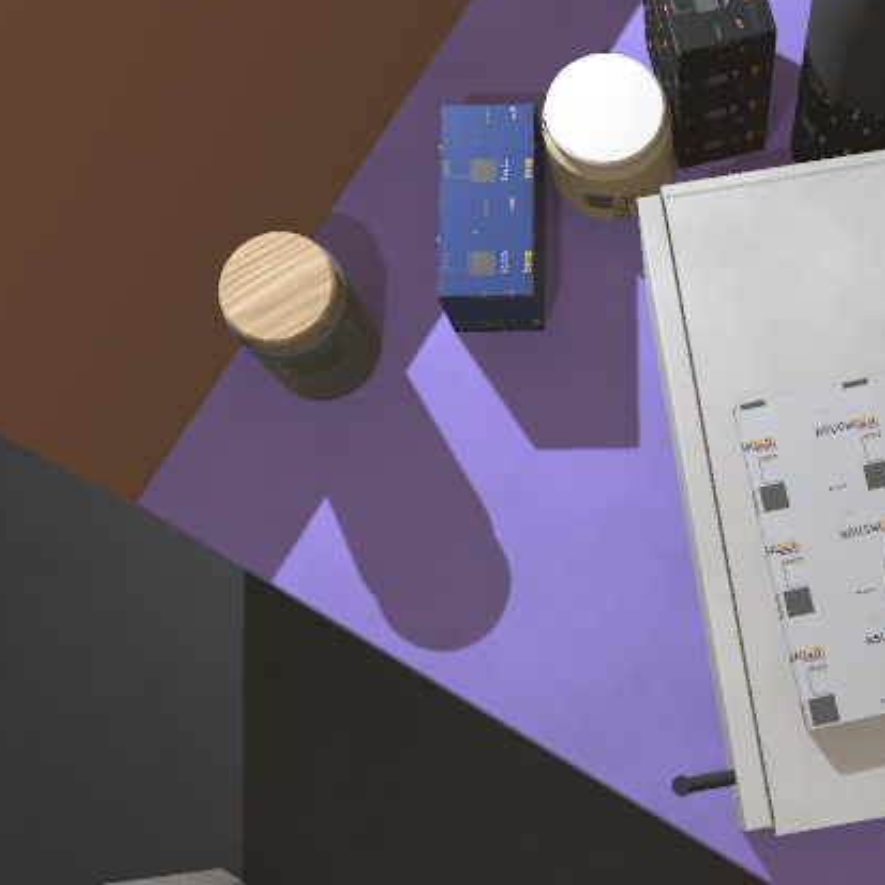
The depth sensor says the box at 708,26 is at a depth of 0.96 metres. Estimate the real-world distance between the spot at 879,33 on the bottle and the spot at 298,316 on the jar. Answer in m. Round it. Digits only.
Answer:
0.37
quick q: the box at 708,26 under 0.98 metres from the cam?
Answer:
yes
